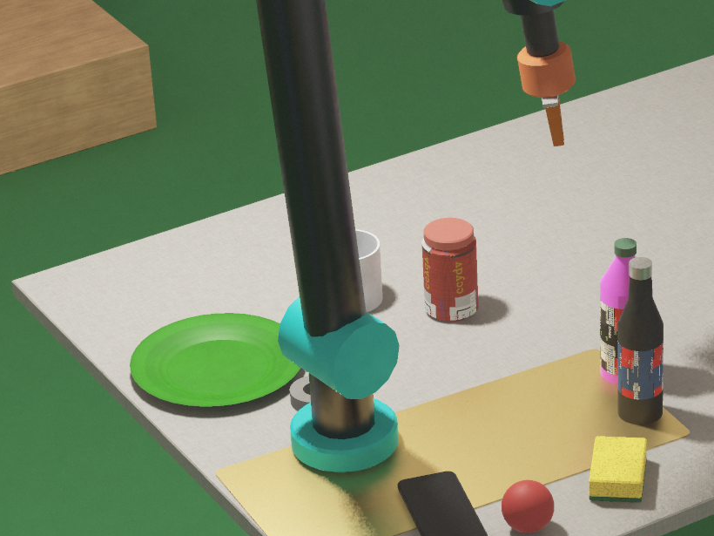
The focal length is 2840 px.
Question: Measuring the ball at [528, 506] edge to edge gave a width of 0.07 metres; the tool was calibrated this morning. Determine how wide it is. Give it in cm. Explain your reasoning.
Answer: Real size ≈ 7.0 cm (from the question)
No estimate is needed, so the answer is 7.0 cm.
